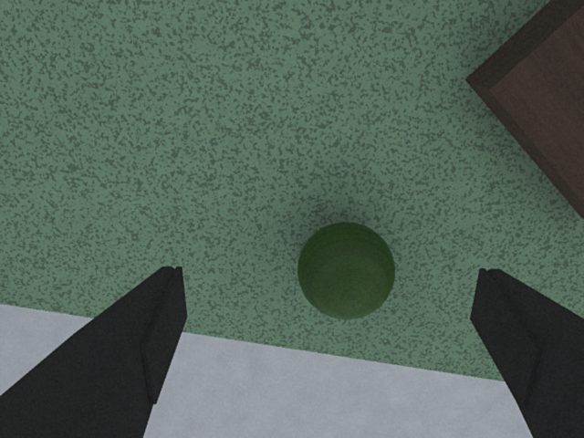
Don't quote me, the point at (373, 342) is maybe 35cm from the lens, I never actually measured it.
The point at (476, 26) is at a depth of 19.3cm.
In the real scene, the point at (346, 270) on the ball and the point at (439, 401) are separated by 114.1cm, point to point.
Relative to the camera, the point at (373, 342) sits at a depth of 26.1cm.
